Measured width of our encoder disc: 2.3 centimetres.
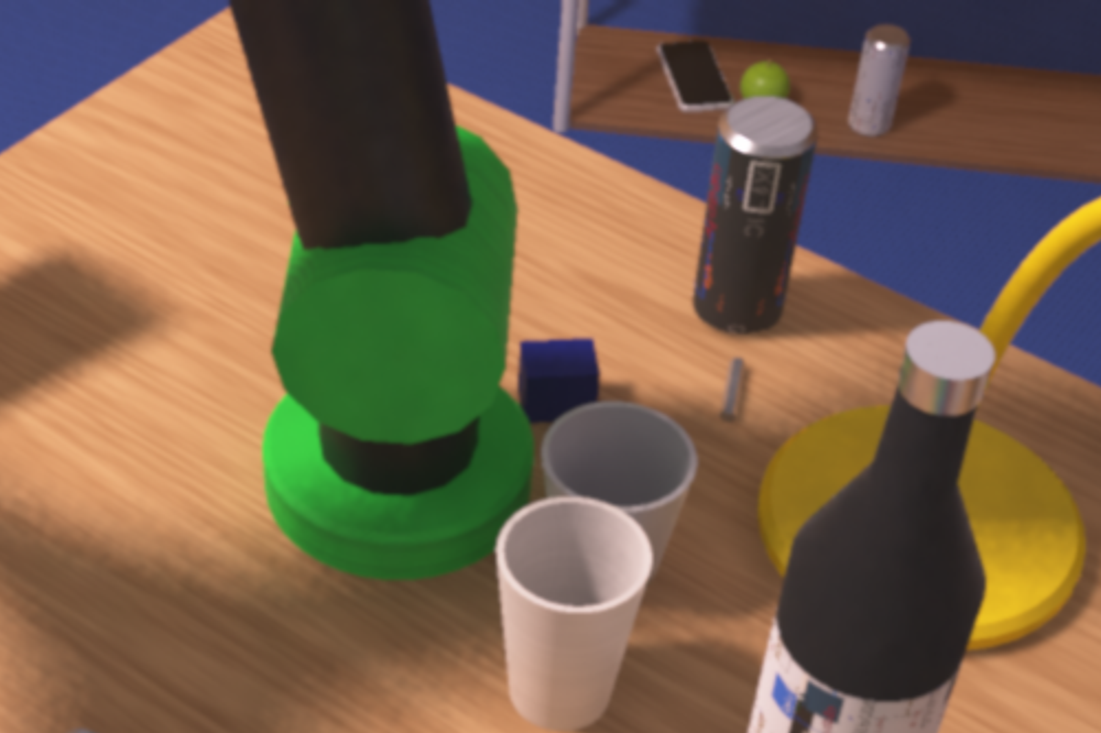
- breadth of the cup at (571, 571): 6 centimetres
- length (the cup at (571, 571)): 11 centimetres
